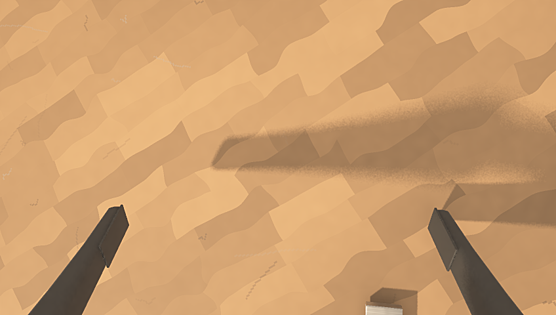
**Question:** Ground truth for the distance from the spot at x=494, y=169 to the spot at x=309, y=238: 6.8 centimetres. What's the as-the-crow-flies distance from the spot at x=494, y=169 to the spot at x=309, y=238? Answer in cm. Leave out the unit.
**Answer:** 6.8

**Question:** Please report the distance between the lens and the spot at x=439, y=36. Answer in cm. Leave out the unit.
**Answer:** 13

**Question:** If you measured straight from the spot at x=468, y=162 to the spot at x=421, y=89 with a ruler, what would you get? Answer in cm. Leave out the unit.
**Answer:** 3

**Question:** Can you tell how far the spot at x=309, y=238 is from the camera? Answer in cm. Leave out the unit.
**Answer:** 13.4

